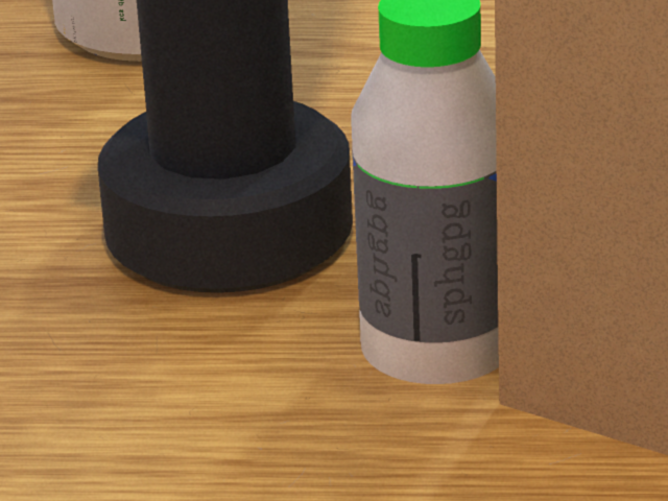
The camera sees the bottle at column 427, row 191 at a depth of 733 mm.
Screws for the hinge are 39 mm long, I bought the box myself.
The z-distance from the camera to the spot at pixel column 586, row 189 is 702 mm.
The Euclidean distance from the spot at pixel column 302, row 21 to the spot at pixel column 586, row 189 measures 320 mm.
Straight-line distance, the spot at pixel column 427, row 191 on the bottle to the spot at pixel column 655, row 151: 79 mm.
